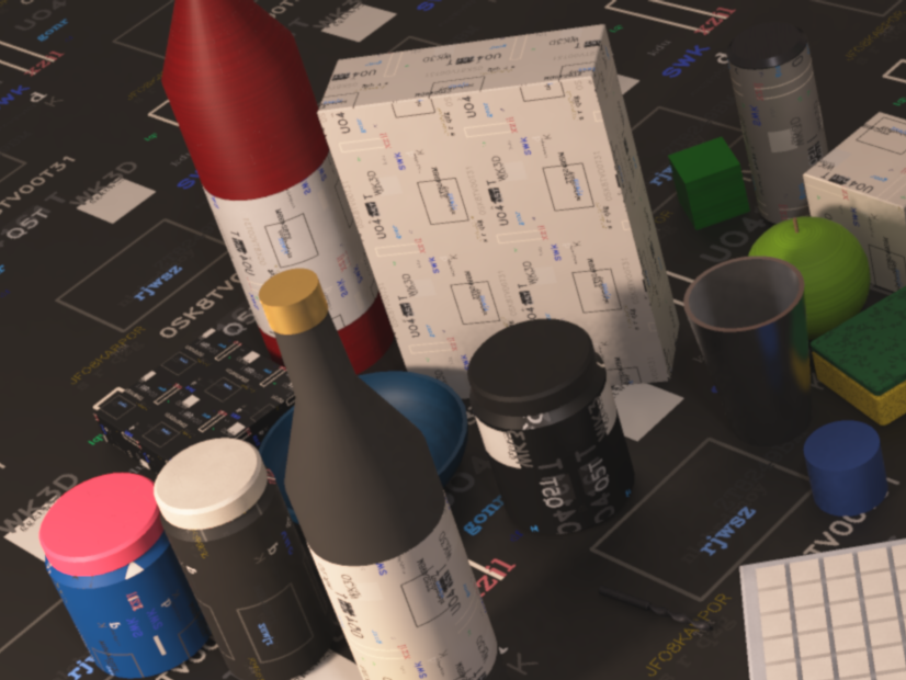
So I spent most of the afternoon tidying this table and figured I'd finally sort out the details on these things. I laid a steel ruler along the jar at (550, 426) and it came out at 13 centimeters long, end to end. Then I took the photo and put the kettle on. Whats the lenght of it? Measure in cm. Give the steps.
Physical size ~ 13.0 cm (your figure)
No estimate is needed, so the answer is 13.0 cm.
